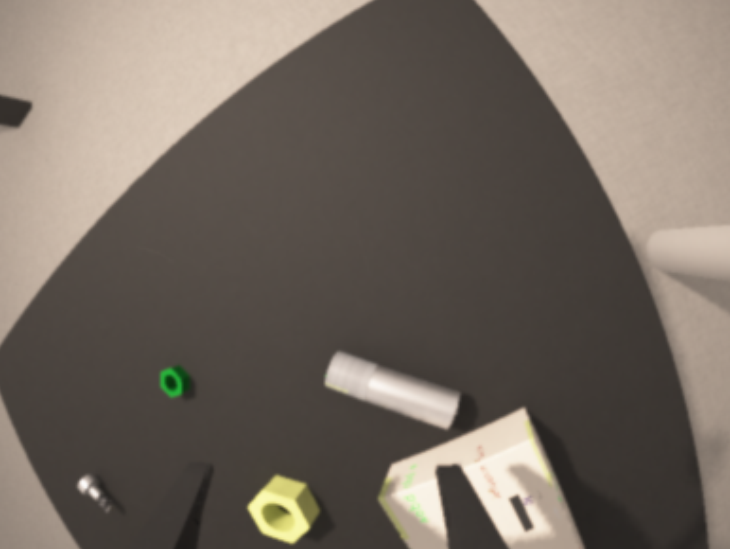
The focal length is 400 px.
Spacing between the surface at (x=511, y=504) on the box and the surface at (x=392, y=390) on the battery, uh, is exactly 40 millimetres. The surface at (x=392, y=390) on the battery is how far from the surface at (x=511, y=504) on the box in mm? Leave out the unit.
40
